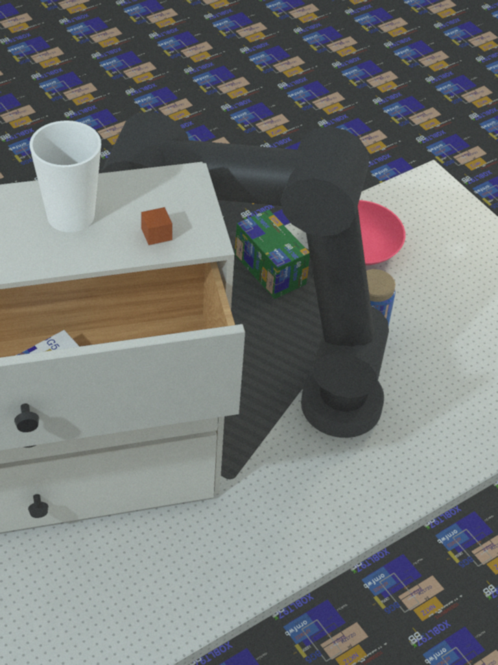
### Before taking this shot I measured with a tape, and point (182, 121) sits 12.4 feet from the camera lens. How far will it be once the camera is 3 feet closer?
9.4 feet

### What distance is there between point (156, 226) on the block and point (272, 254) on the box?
approximately 2 feet

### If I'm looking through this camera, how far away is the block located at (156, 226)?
approximately 4.7 feet

